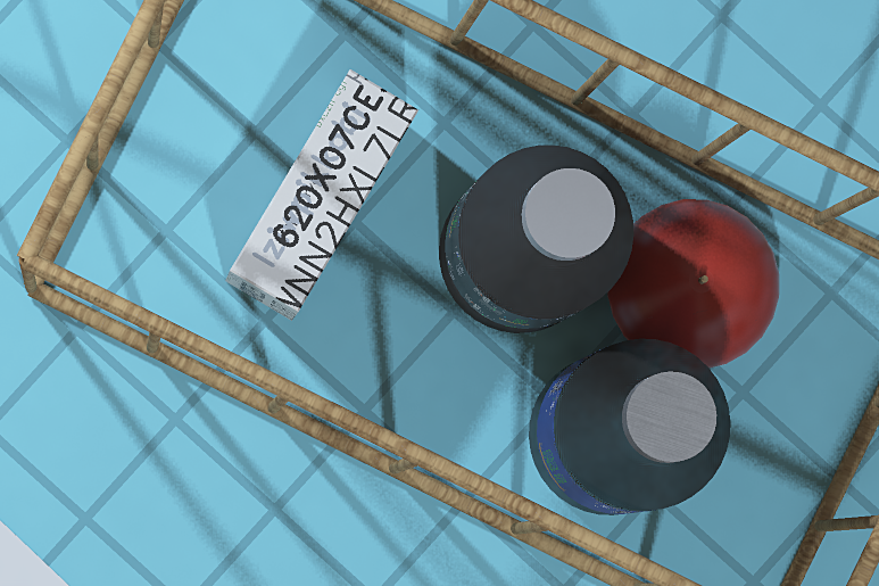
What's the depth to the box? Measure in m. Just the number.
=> 2.05
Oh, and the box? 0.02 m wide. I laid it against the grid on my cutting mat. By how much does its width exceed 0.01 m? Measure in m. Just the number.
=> 0.01
